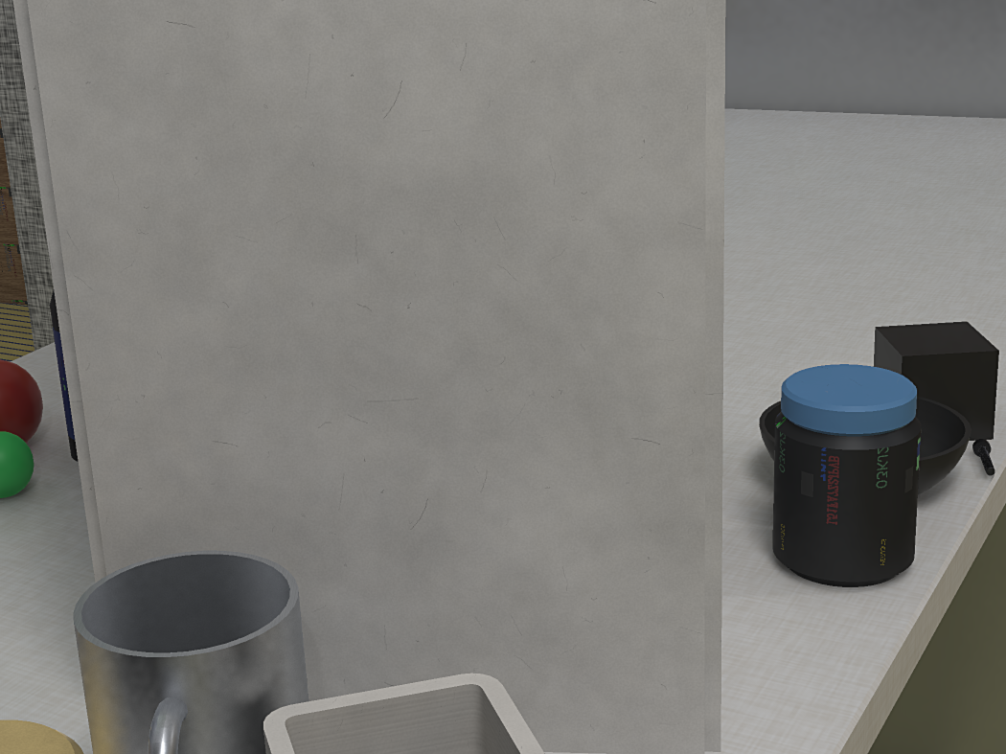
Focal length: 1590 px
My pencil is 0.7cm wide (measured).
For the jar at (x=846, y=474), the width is 6.6cm.
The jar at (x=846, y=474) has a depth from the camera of 74.8cm.
